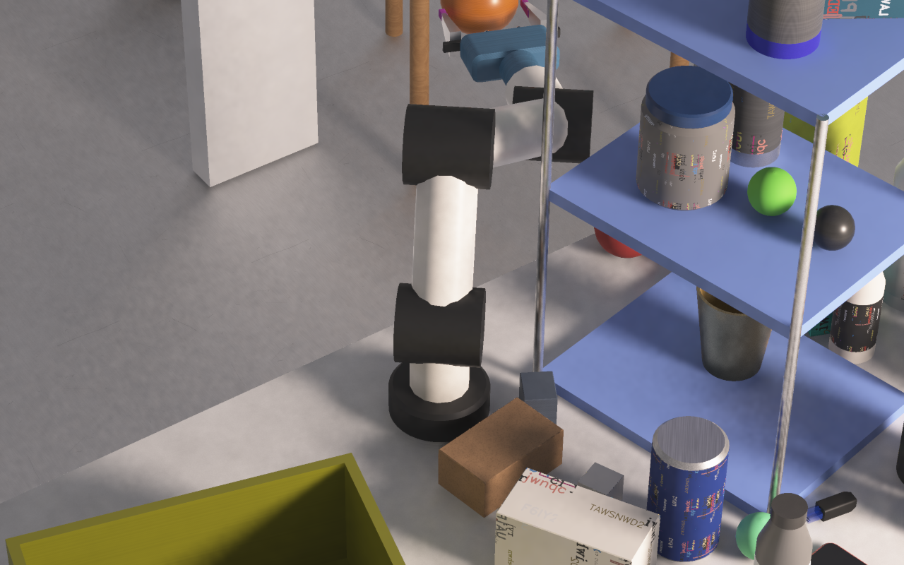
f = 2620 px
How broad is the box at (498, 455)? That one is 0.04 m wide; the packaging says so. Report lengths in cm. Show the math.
True span ≈ 4.0 cm (from the question)
There's nothing to calculate: the width is 4.0 cm.
